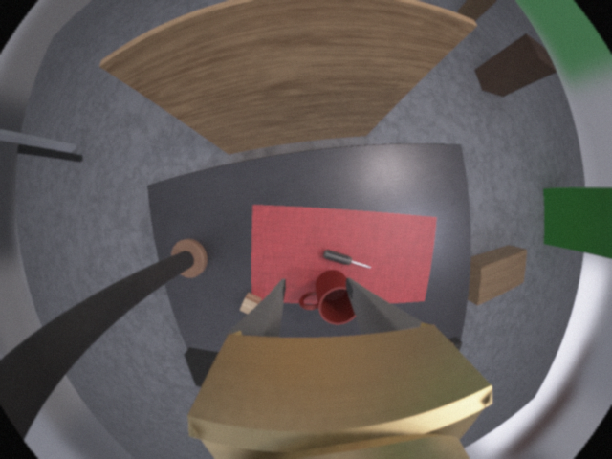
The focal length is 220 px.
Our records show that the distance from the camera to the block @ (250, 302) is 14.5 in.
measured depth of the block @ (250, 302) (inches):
14.5
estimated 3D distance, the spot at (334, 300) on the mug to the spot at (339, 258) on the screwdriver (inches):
3.4
